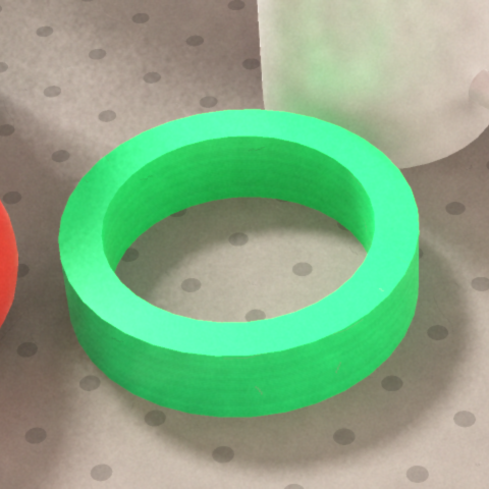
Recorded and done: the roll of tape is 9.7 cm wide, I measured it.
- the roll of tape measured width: 9.7 cm
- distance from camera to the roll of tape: 51.9 cm
